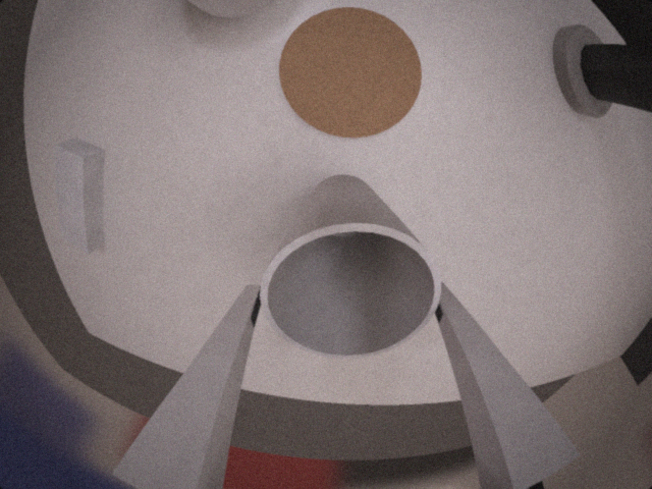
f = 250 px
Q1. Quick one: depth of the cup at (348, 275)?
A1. 16 cm

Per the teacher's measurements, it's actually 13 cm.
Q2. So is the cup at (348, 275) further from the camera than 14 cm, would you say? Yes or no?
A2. no

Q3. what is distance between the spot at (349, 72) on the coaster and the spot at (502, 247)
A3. 16 cm

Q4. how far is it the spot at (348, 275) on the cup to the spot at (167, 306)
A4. 18 cm

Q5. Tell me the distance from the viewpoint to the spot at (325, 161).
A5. 14 cm

